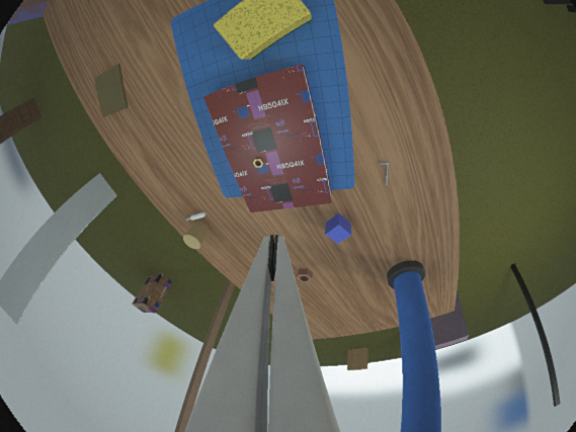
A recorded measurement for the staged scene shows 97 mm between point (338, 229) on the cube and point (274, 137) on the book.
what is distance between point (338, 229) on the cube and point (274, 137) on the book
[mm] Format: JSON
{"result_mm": 97}
